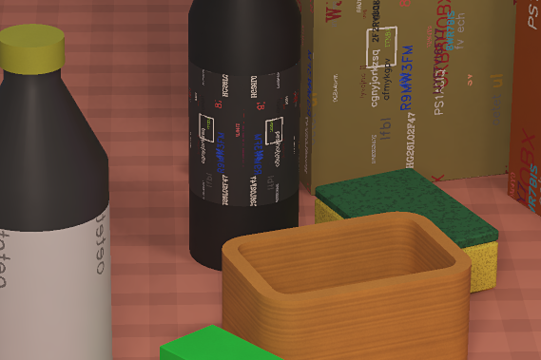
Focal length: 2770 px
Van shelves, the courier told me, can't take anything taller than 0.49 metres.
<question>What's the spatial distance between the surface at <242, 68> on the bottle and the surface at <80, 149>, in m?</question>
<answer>about 0.21 metres</answer>
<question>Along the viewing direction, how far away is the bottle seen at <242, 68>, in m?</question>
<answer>about 1.45 metres</answer>
